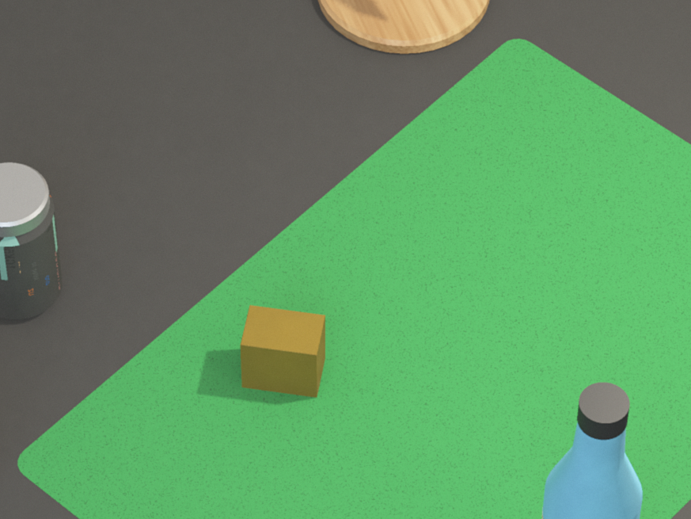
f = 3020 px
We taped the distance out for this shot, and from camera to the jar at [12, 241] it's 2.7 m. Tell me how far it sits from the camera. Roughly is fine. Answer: Depth: 2.7 m.
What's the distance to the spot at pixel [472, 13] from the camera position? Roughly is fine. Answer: The camera is 3 m from the spot at pixel [472, 13].
